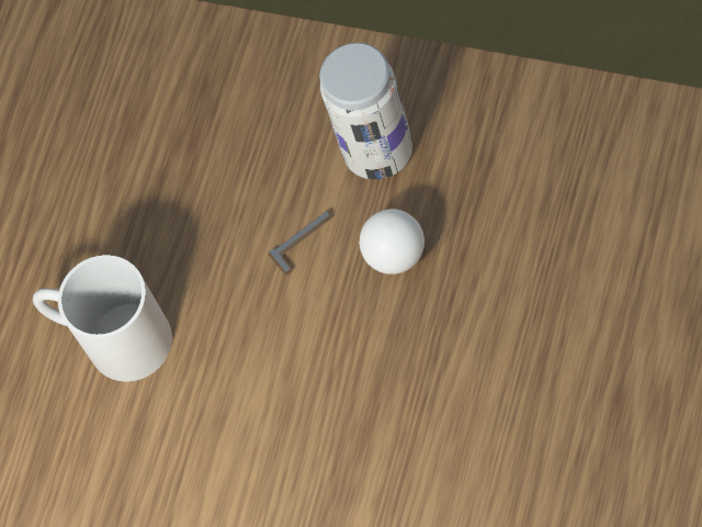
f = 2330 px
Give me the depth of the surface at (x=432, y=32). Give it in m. 2.99 m
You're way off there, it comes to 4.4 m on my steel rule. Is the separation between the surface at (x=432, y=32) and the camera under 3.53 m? no
